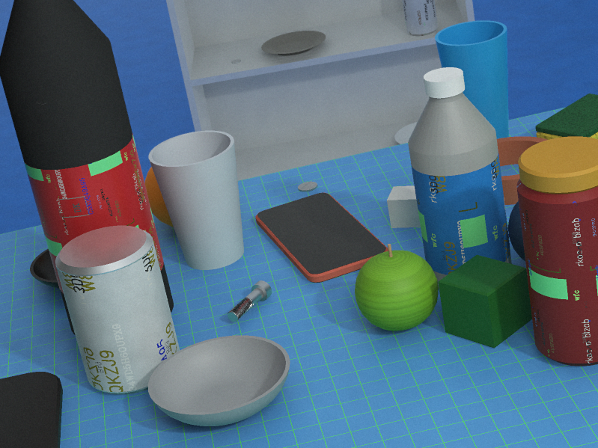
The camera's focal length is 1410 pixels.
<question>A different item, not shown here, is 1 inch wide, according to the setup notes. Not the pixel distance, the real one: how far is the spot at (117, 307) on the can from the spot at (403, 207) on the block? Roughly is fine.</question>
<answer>I get 12 inches.</answer>
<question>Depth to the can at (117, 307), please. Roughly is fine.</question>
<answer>The depth is 40 inches.</answer>
